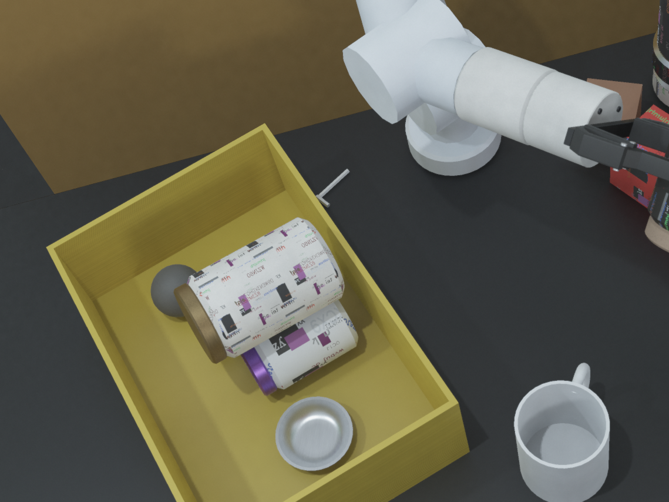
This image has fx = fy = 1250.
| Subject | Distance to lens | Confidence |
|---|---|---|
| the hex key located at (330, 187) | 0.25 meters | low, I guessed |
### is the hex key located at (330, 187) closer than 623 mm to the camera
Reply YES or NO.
NO

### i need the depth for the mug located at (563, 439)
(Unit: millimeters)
1199 mm

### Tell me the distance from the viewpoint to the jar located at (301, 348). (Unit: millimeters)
1228 mm

